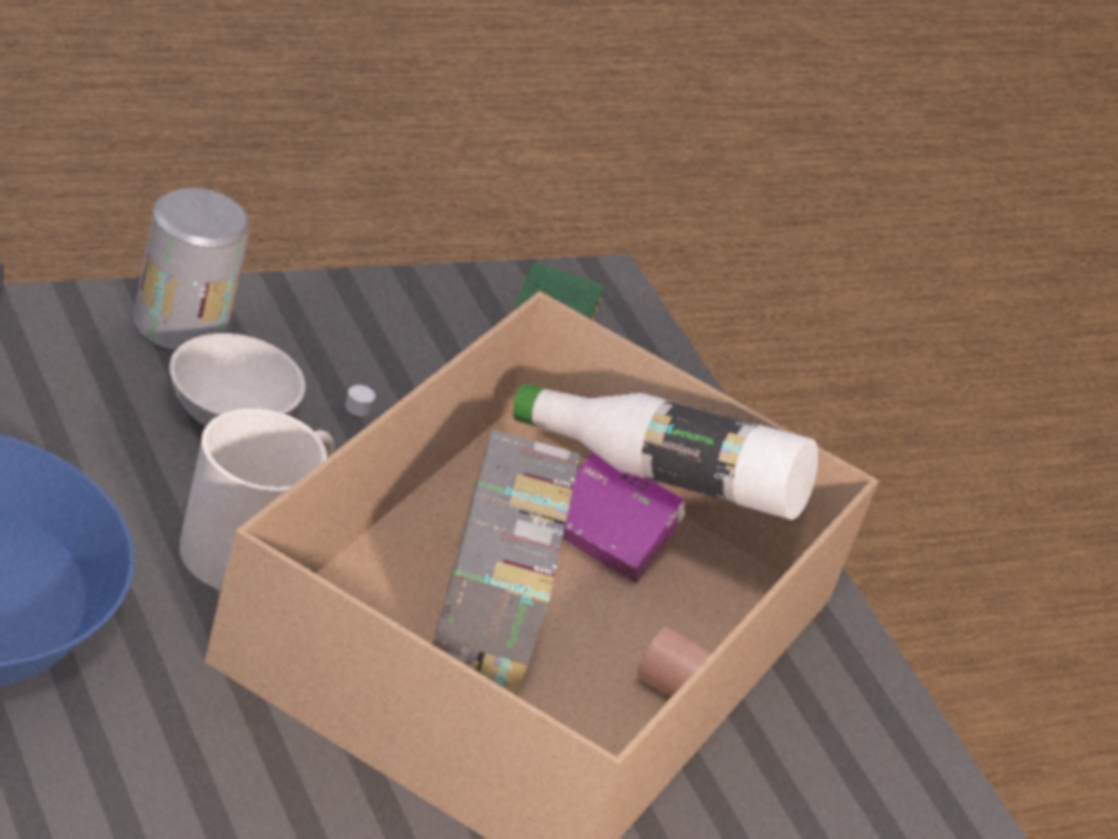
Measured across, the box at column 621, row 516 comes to 8 centimeters.
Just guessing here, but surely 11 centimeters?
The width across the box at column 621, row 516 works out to 8 centimeters.
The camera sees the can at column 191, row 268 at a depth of 209 centimeters.
